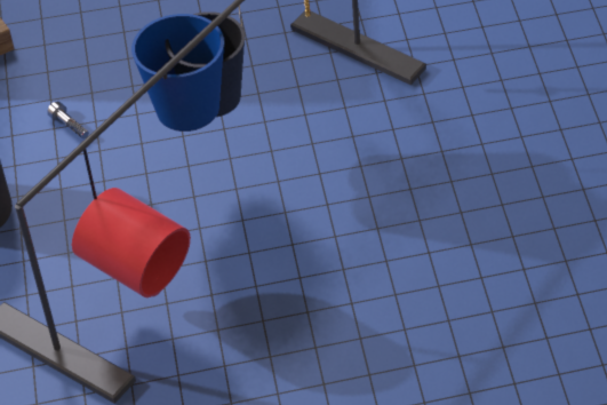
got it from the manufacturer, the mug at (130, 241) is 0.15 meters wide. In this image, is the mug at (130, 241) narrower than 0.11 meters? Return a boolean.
False

